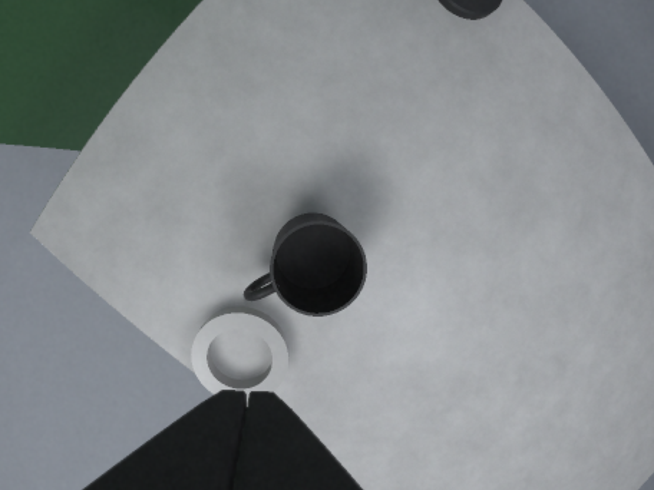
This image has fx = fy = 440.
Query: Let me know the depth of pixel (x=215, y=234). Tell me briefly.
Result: That's 480 millimetres.
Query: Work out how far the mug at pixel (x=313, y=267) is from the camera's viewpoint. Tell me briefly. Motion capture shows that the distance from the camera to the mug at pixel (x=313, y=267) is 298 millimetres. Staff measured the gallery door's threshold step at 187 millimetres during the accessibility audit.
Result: You said it's 298 millimetres.
